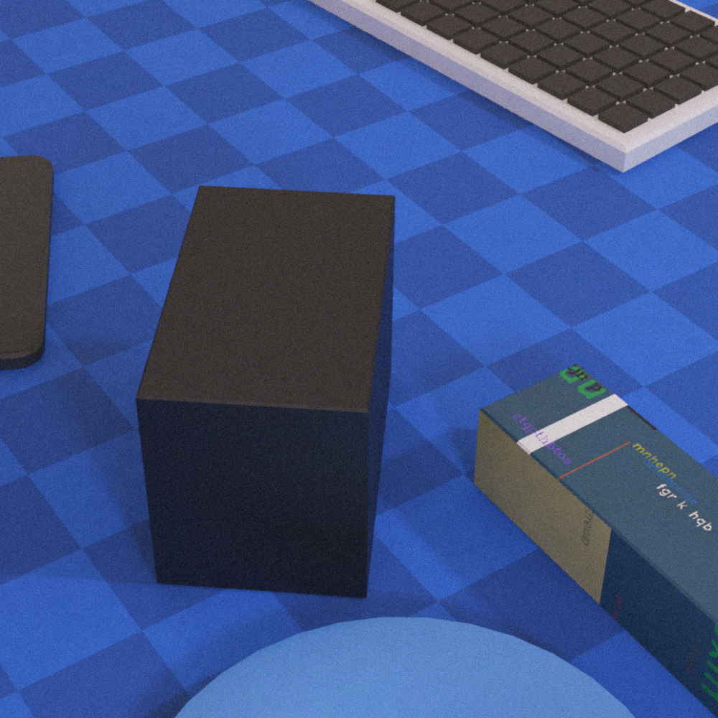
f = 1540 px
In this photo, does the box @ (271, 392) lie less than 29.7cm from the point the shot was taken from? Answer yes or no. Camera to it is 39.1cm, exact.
No
